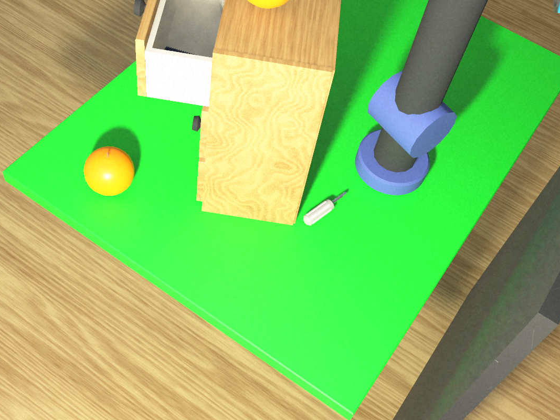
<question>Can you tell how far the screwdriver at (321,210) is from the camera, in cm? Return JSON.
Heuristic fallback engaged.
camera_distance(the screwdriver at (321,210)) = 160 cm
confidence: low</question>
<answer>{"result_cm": 126.4}</answer>
